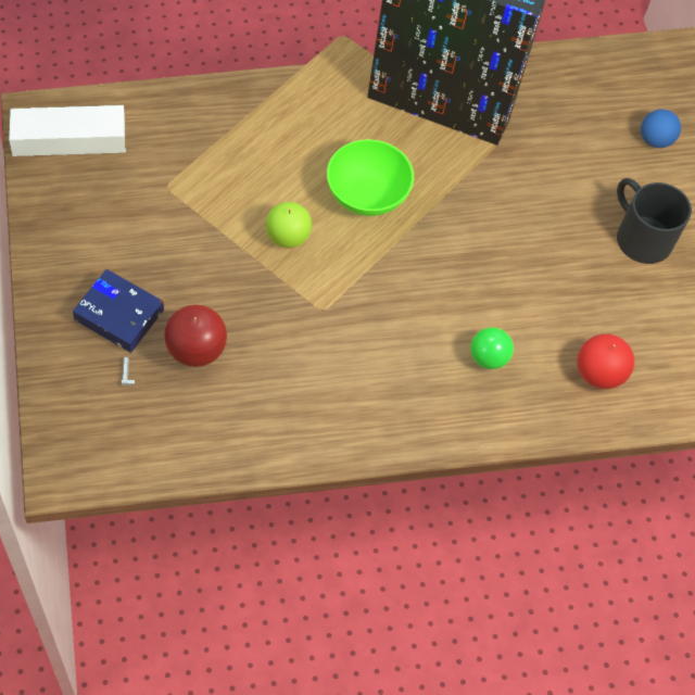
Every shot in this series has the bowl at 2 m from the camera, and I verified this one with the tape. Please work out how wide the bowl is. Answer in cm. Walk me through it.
Distance = 200.0 cm (as stated)
Endpoints: (328, 178), (413, 178)
Apparent size = 413 - 328 = 85 px
Focal length ≈ 1370 px
Physical size = distance * apparent size / focal length = 200.0 * 85 / 1370 = 12.4 cm
